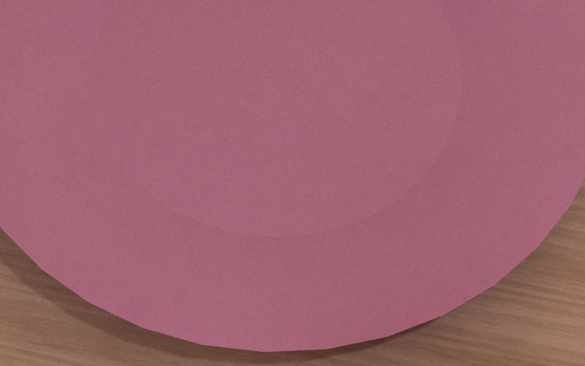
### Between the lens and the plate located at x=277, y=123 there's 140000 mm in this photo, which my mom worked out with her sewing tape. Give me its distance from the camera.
About 603 mm, going by the photo. Is 140000 mm a typo?

